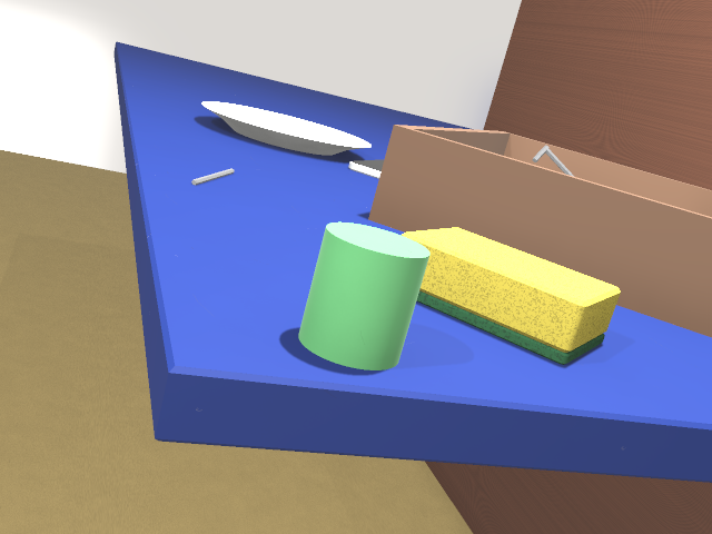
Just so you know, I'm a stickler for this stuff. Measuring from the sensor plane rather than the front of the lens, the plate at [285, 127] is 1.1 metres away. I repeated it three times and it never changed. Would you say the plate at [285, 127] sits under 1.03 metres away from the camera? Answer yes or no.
No.
